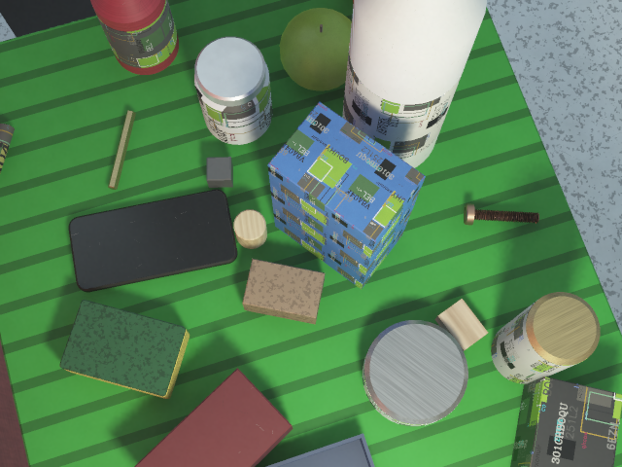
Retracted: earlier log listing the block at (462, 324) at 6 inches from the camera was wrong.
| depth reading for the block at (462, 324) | 30 inches |
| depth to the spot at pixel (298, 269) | 29 inches |
